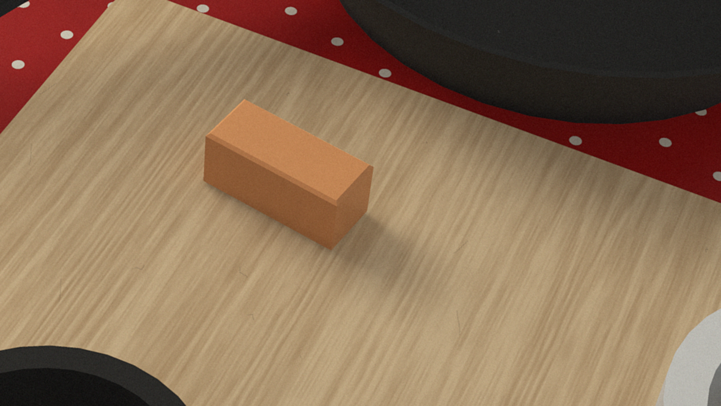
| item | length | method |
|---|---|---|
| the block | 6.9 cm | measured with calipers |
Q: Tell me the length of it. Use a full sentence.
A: The true length of the block, not its pixel size, is 6.9 cm.
